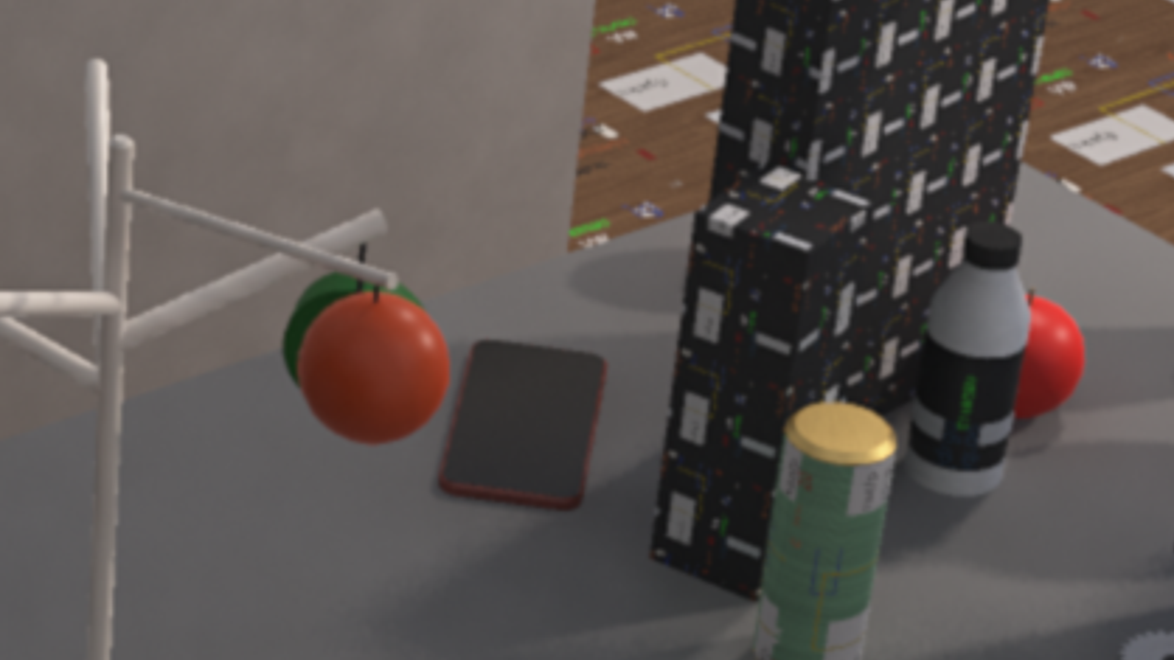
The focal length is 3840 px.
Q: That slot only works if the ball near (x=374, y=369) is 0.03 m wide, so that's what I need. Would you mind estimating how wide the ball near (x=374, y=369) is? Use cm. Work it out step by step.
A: Distance from the camera ≈ 141.8 cm
Edge pixels: (299, 367), (447, 367)
Span in pixels = 447 - 299 = 148 px
Real span = distance from the camera · span in pixels / focal length = 141.8 · 148 / 3840 = 5.5 cm
